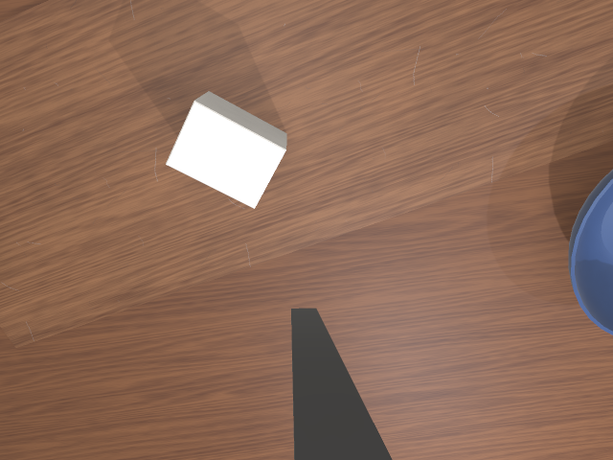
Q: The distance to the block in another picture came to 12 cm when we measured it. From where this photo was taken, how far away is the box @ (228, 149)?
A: I'd say 32.3 cm.
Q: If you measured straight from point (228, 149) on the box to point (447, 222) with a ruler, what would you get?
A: About 21 cm apart.
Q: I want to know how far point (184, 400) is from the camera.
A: Point (184, 400) sits about 48.4 cm away.
